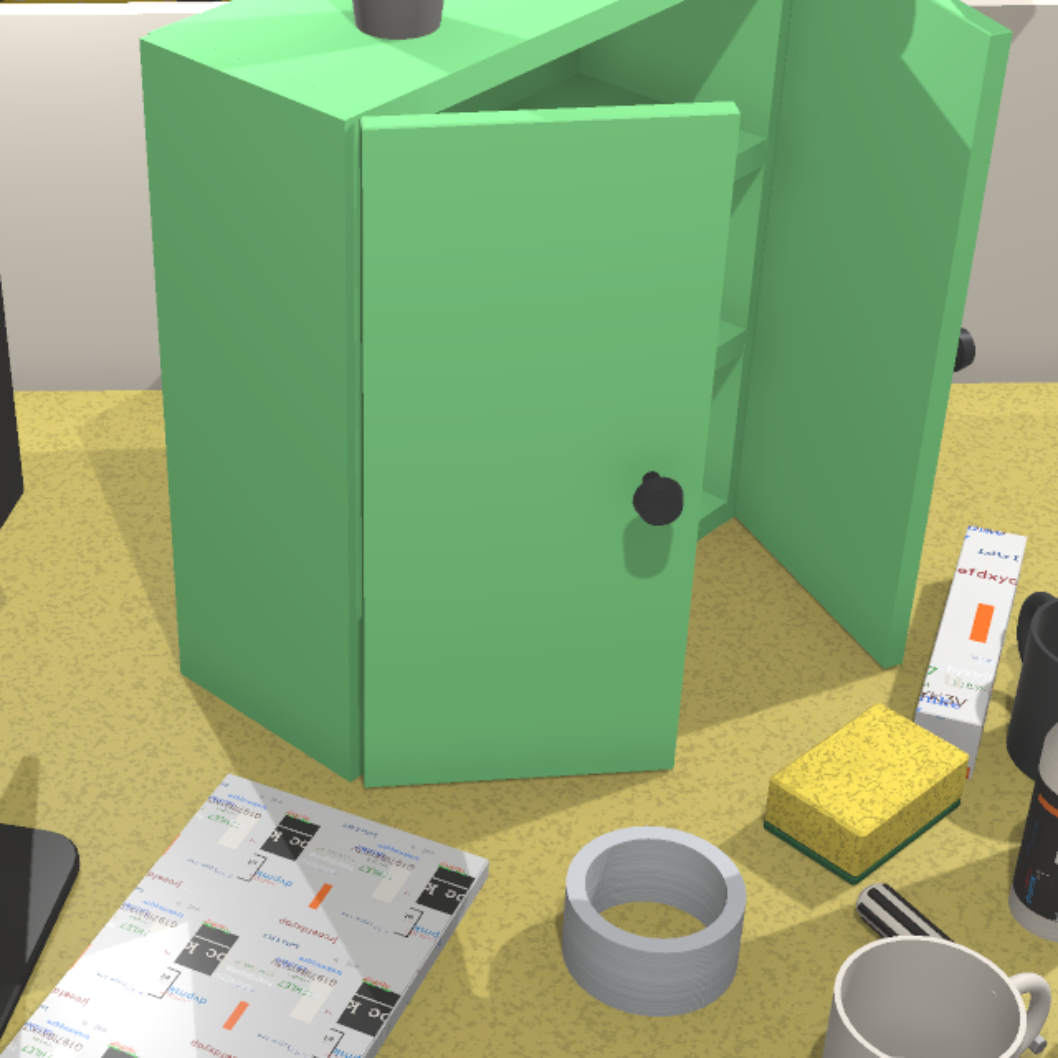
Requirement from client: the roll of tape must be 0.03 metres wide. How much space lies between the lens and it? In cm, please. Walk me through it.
Actual size ≈ 9.3 cm
Opposite edges: (563, 915), (741, 927)
Size in pixels = √((741 − 563)² + (927 − 915)²) = 178 px
Focal length ≈ 2200 px
Distance from the camera = focal length × actual size ÷ size in pixels = 2200 × 9.3 ÷ 178 = 114.9 cm
